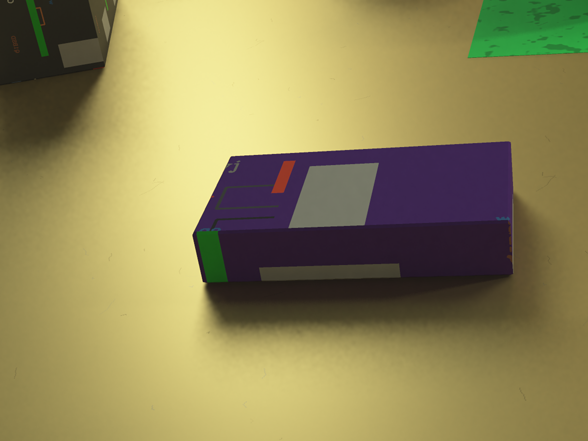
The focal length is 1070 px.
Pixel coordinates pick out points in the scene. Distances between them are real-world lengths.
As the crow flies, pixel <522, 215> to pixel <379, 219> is 0.06 m.
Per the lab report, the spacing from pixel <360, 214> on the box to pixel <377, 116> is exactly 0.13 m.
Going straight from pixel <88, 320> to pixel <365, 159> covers 0.12 m.
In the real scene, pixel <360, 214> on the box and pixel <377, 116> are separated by 0.13 m, point to point.
